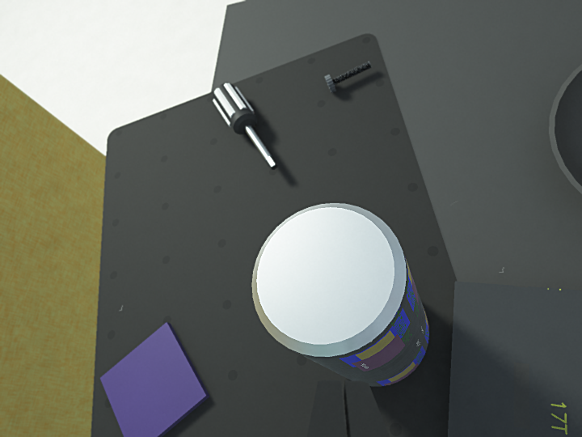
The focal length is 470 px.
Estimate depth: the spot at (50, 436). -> 0.664 m
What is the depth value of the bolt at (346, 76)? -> 0.375 m
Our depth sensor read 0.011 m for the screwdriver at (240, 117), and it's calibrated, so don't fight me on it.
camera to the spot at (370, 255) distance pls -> 0.186 m
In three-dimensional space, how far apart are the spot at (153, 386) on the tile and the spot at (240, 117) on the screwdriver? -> 0.212 m
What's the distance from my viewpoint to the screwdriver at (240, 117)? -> Roughly 0.378 m. The 0.011 m figure must have the wrong number or unit.
